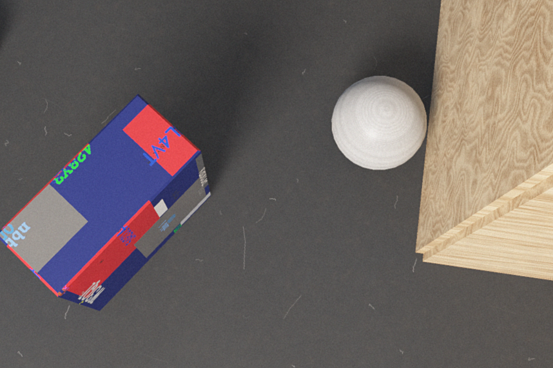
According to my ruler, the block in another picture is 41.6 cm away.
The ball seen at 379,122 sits 34 cm from the camera.
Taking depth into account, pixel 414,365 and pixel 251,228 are 9 cm apart.
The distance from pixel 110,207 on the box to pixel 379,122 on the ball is 11.7 cm.
